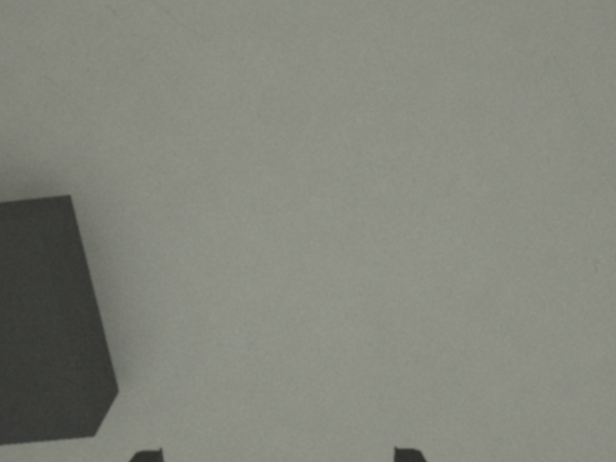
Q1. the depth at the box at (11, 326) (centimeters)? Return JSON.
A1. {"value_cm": 22.9}

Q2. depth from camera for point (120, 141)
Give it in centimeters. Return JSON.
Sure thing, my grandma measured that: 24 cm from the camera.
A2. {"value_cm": 24}

